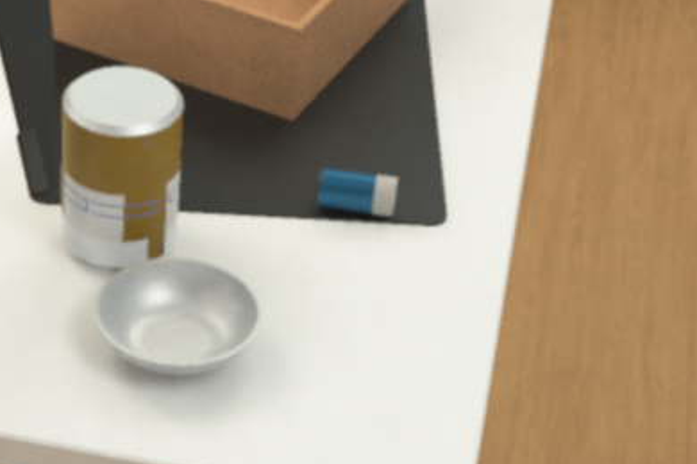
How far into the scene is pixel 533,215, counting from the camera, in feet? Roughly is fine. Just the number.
8
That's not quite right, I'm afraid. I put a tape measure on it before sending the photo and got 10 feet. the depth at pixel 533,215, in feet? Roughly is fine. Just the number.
10
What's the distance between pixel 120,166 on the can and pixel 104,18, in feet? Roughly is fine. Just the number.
1
